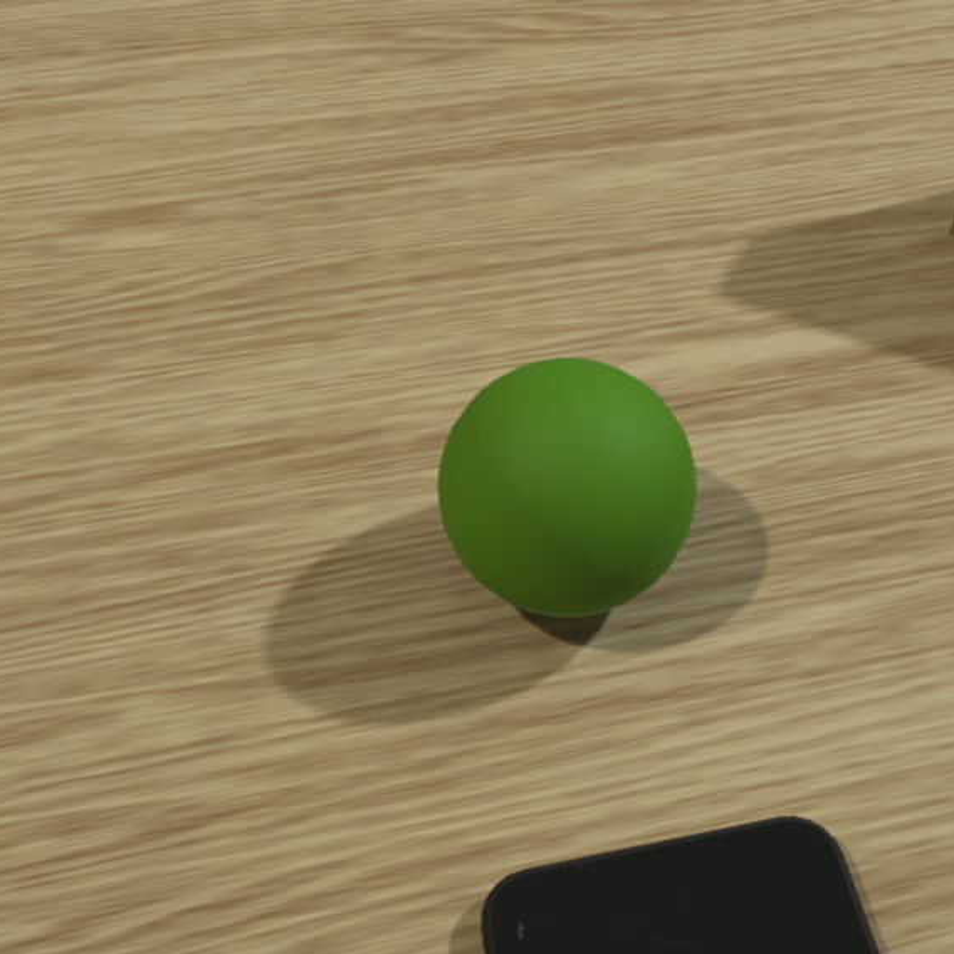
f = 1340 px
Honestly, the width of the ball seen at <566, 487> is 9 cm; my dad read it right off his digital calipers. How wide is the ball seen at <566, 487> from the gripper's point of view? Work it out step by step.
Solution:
True span ≈ 9.0 cm (your figure)
No estimate is needed, so the answer is 9.0 cm.
